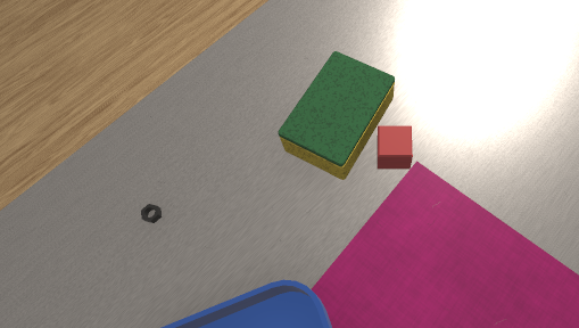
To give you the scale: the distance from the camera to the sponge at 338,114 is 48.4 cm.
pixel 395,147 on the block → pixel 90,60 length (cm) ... 180.4
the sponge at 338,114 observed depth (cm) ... 48.4
